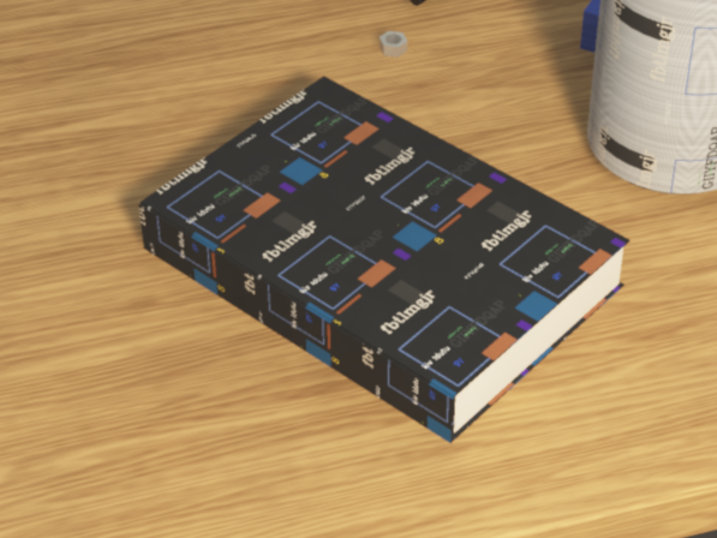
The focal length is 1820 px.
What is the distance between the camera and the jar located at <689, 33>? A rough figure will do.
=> 79 centimetres
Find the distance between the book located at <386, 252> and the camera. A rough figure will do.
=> 79 centimetres
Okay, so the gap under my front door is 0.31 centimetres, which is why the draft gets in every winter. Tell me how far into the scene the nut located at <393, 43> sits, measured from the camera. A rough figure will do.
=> 94 centimetres
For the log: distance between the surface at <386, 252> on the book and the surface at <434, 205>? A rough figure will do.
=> 4 centimetres
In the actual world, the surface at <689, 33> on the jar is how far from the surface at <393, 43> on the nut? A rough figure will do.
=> 20 centimetres
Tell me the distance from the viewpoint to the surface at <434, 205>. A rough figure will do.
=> 81 centimetres
